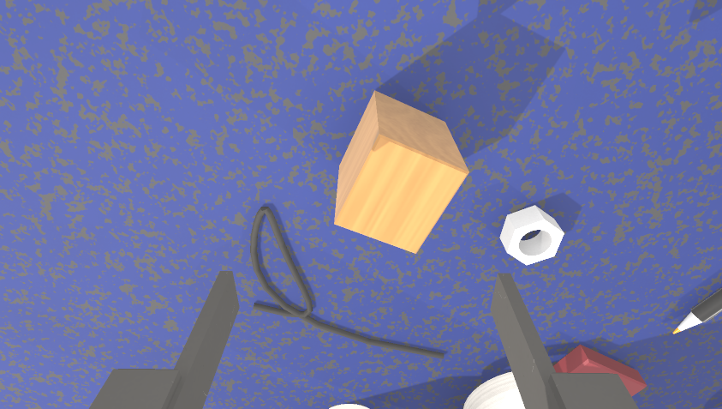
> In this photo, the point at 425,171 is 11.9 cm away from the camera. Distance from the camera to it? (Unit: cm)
11.9 cm
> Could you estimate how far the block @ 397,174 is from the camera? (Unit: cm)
Approx. 11.9 cm
